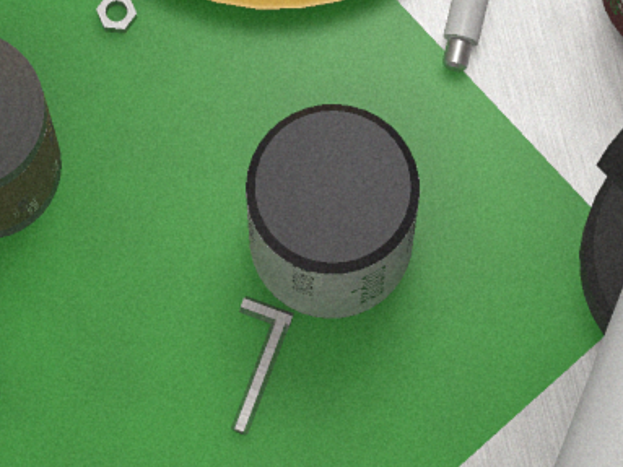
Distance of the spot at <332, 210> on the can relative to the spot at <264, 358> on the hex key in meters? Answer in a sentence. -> The vector from the spot at <264, 358> on the hex key to the spot at <332, 210> on the can has a length of 0.12 m.
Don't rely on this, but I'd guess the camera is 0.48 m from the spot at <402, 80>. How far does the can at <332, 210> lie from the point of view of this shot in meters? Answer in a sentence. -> The range from the camera to the can at <332, 210> is 1.48 m.
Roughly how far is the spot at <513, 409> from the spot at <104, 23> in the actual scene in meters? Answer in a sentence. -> The direct distance between the spot at <513, 409> and the spot at <104, 23> works out to 0.26 m.
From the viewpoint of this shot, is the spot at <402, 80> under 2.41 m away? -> Yes
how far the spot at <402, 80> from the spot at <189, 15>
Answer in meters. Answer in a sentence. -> Between the spot at <402, 80> and the spot at <189, 15>, the distance is 0.1 m.
